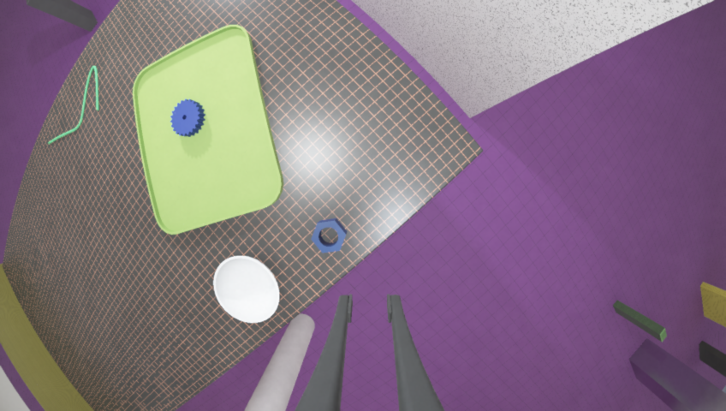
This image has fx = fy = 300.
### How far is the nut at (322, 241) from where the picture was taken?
Approx. 383 millimetres

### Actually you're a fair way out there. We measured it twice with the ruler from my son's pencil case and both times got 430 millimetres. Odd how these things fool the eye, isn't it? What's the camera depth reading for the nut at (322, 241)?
430 millimetres

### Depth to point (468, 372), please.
Approx. 1195 millimetres

